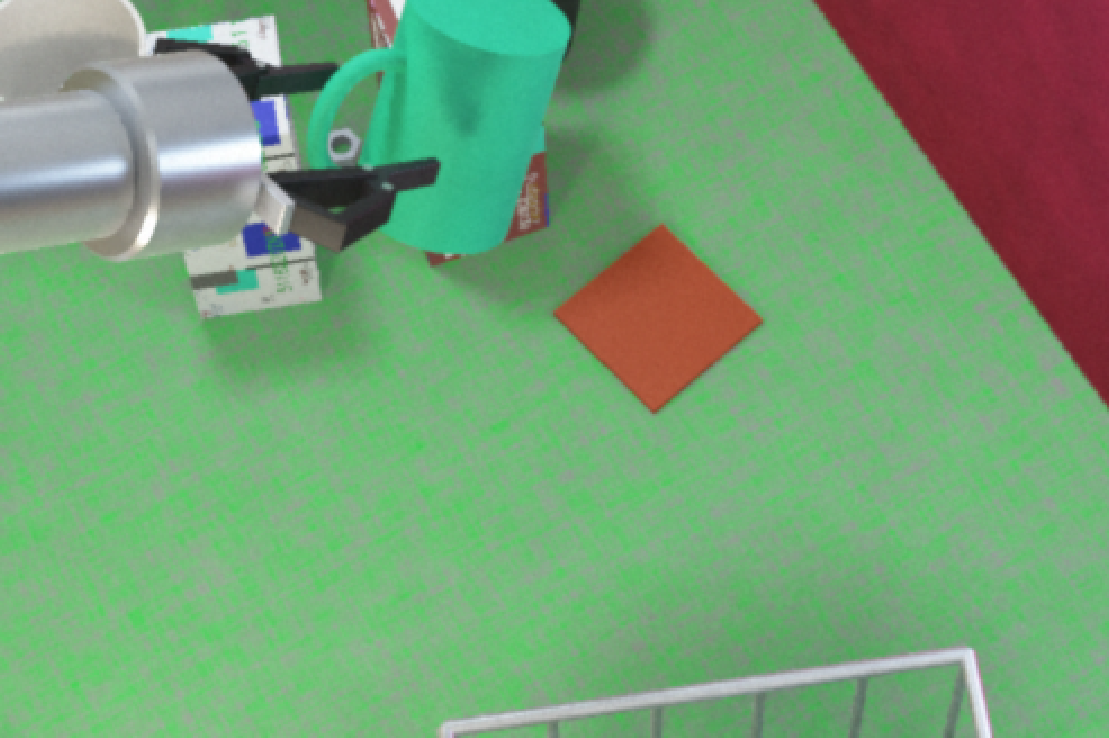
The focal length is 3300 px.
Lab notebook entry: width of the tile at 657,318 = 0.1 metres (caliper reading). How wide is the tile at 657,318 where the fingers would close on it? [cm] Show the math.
True size: about 10.0 cm (given)
Answer: 10.0 cm
